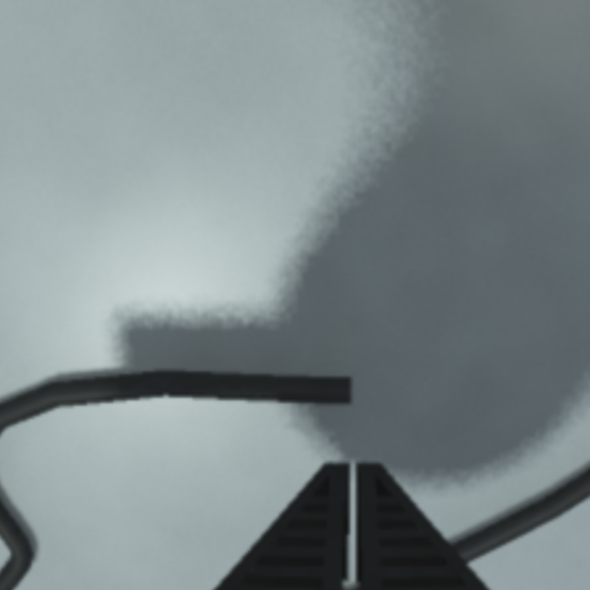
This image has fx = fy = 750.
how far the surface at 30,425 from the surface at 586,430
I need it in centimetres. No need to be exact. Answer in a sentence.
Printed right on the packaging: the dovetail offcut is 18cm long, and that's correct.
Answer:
That's roughly 13cm.
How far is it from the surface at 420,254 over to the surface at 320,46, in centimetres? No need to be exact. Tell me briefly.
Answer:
Just about 5cm.
